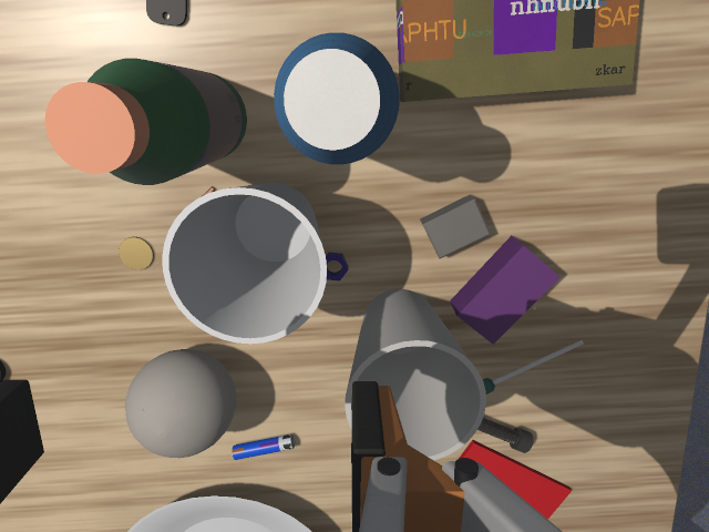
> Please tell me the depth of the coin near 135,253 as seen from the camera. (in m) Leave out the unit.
0.325
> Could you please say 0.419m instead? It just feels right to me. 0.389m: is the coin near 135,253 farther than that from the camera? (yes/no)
no
